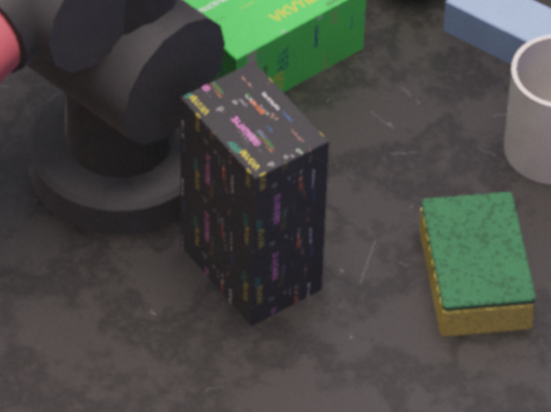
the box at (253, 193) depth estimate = 2.43 m
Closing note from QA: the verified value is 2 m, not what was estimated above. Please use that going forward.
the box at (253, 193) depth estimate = 2 m
